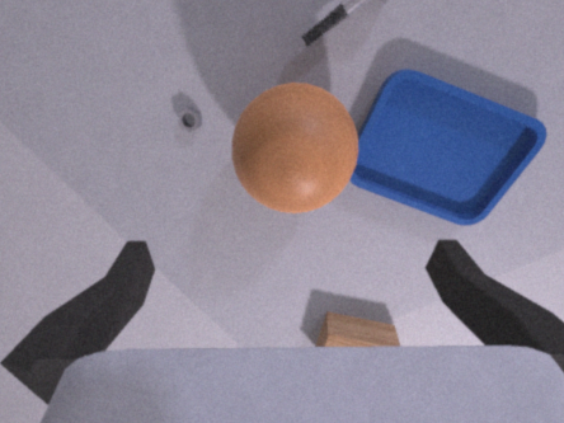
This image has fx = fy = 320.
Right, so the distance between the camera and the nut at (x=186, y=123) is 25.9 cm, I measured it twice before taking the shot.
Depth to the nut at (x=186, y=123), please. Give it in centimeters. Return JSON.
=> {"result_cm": 25.9}
